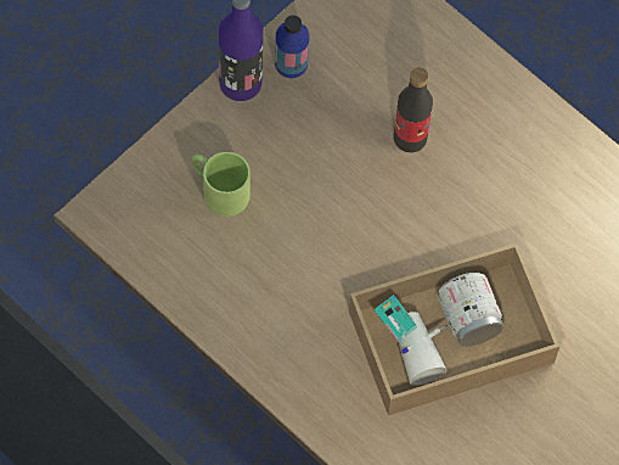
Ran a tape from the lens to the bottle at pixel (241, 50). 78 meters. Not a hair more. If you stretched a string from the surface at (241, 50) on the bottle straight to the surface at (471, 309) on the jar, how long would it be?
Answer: Approx. 0.6 meters.
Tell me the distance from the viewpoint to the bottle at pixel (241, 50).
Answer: About 4.3 meters, going by the photo. Is 78 meters a typo?
